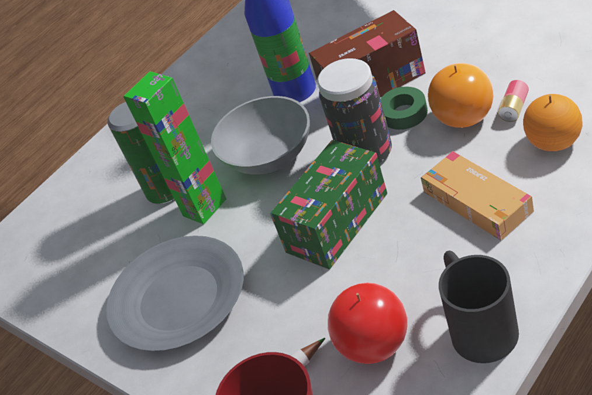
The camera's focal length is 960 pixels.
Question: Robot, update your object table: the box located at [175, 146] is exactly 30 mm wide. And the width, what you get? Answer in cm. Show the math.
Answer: True size = 3.0 cm (given)
So the width is 3.0 cm.
